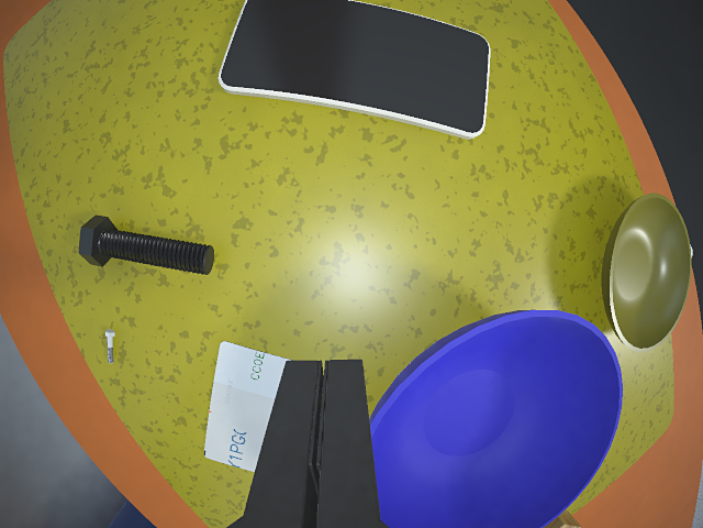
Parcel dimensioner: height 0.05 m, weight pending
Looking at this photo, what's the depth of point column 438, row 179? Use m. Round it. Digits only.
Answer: 0.18
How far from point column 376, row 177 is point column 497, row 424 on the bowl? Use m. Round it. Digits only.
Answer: 0.17
